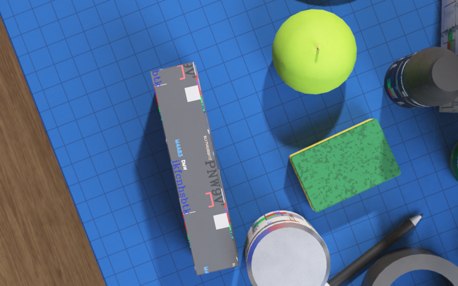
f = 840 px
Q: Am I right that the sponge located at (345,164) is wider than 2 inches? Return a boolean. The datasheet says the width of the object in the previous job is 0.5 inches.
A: True.
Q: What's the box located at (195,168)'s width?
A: 1.6 inches.
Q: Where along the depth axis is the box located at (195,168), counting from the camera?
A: 29.7 inches.
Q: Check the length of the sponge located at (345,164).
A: 3.7 inches.
